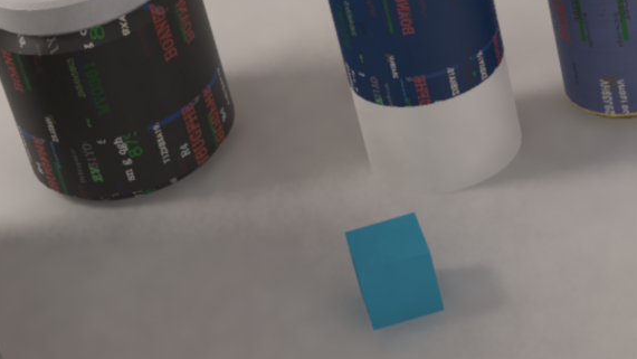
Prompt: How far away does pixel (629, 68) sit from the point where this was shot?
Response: 31.7 in

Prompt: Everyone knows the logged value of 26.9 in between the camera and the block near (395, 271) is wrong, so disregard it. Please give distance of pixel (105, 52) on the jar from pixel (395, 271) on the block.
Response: 6.1 in

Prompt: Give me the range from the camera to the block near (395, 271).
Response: 29.1 in

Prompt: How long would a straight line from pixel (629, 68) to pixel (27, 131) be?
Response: 9.4 in

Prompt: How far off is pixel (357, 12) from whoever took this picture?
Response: 30.5 in

